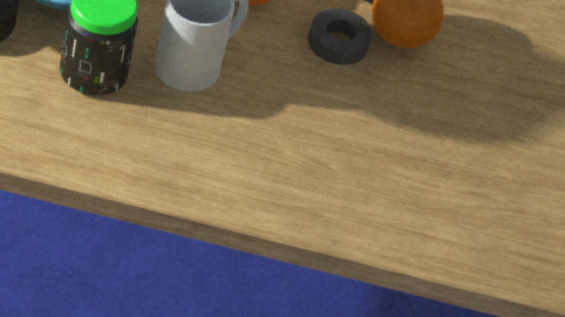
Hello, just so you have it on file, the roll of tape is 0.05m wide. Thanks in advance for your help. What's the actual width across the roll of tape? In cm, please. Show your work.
Actual size ~ 5.0 cm (given)
So the width is 5.0 cm.
